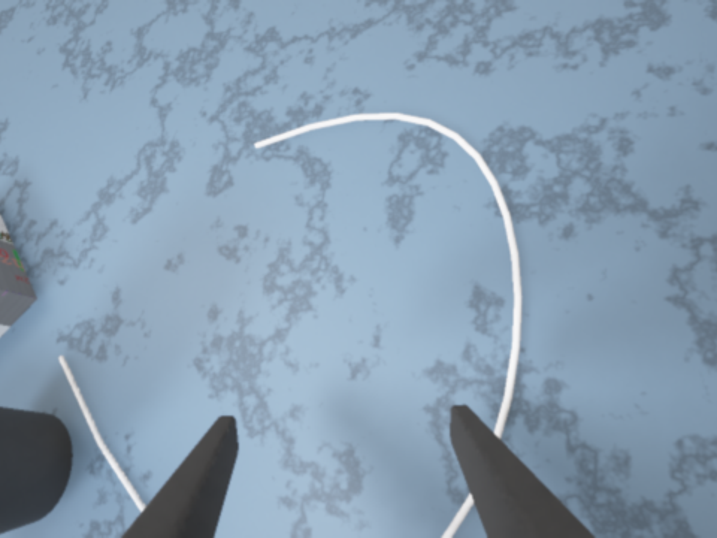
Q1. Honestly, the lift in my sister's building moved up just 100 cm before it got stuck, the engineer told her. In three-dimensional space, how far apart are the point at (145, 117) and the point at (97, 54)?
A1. 9.8 cm.

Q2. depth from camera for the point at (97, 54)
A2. 36.9 cm.

